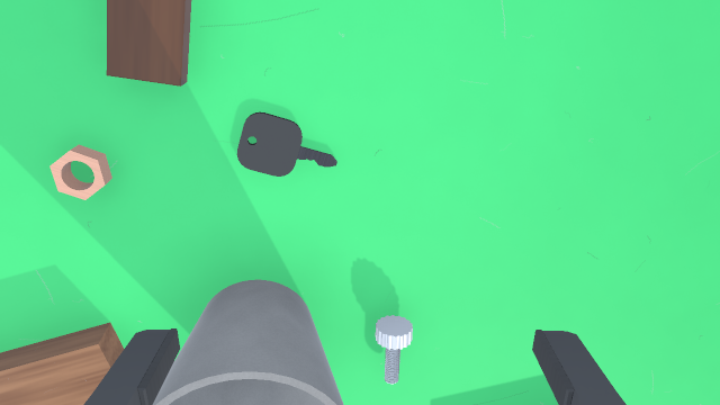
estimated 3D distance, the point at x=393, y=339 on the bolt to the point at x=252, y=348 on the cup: 9cm
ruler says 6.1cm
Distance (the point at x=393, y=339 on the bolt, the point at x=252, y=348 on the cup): 6.1cm
